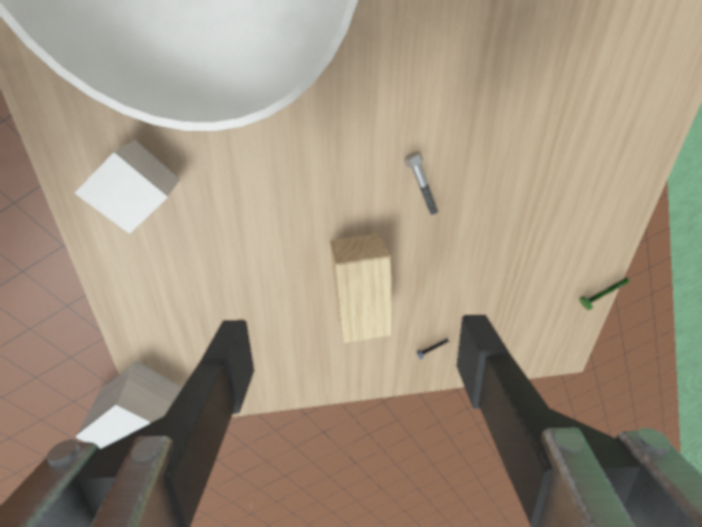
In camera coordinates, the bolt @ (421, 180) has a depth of 217 millimeters.
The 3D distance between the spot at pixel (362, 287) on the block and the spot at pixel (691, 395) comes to 2361 millimeters.
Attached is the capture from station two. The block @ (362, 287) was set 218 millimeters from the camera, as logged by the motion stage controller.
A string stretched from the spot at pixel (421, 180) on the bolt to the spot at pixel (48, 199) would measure 202 millimeters.
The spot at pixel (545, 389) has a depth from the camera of 349 millimeters.
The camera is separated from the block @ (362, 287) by 218 millimeters.
